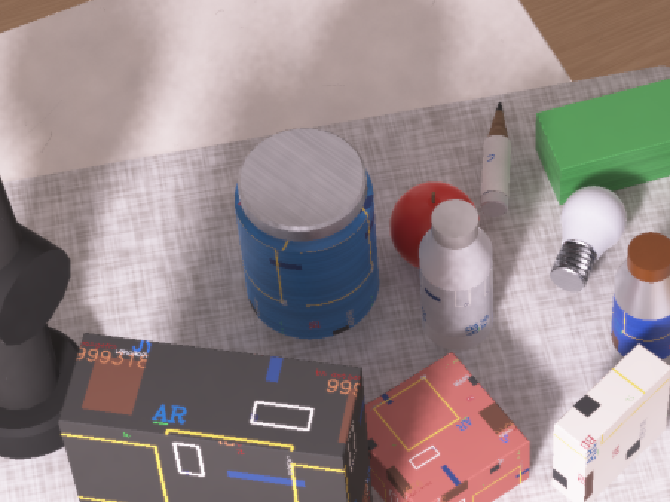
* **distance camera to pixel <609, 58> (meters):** 2.62
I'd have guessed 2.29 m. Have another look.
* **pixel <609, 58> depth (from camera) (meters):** 2.62
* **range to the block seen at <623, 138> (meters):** 1.74
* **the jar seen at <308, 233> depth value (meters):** 1.61
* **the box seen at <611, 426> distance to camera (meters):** 1.58
